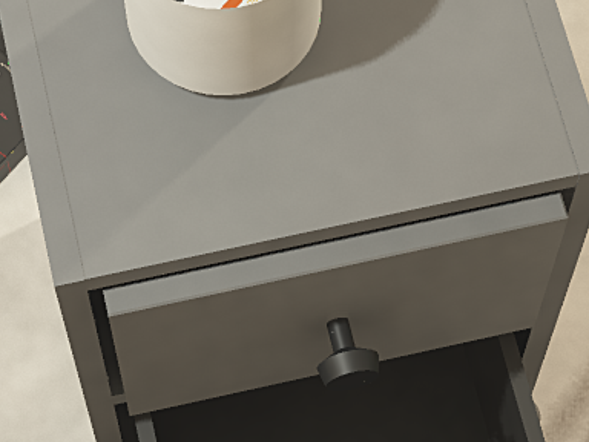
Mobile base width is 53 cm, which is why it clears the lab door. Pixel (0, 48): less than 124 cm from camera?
nope

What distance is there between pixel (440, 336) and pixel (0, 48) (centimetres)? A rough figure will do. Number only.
66

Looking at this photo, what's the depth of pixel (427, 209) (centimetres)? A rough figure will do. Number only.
87

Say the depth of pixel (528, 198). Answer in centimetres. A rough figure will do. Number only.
91

